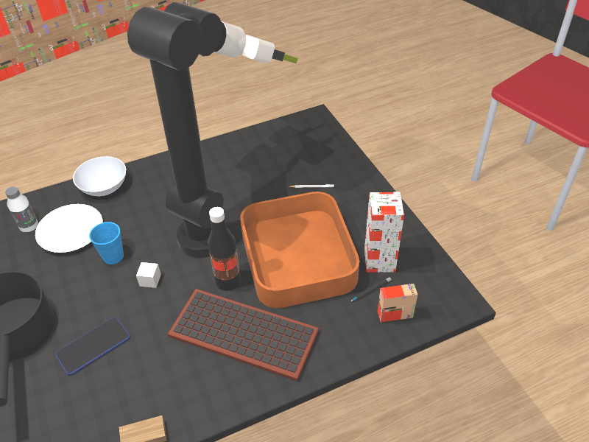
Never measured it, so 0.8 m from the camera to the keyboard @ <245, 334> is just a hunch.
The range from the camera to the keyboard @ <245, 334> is 1.3 m.
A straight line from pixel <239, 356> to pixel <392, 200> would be 0.5 m long.
